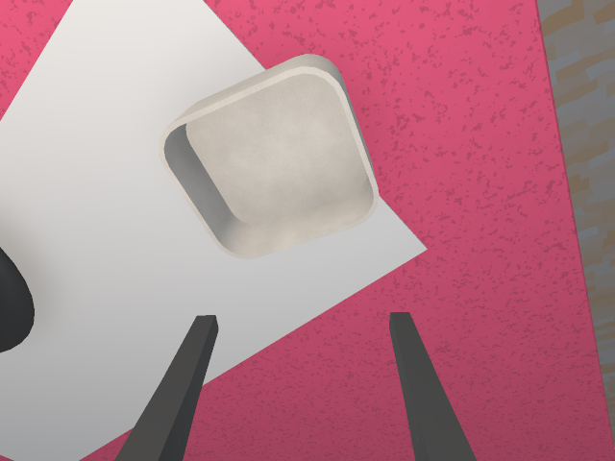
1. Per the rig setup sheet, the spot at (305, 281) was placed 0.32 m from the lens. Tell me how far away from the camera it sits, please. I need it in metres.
0.32 m
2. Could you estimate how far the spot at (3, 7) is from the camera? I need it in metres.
0.217 m
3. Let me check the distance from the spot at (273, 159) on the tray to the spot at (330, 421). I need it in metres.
0.338 m
